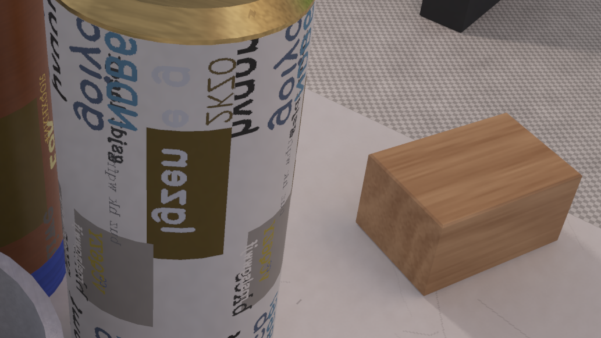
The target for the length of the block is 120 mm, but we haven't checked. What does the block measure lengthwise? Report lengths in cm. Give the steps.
Depth ≈ 32.2 cm
Endpoints: (369, 236), (559, 157)
Apparent size = sqrt((559 - 369)^2 + (236 - 157)^2) = 206 px
Focal length ≈ 920 px
Physical size = depth * apparent size / focal length = 32.2 * 206 / 920 = 7.2 cm
